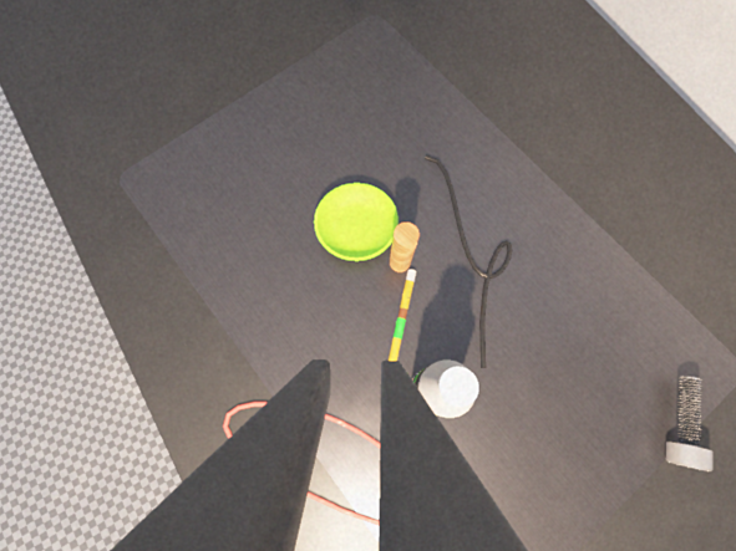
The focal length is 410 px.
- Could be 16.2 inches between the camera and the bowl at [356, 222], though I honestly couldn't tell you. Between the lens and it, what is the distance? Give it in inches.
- 20.1 inches, roughly.
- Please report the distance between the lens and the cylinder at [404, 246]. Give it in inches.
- Estimated at 16.4 inches.
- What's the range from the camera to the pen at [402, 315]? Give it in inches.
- Around 18.5 inches.
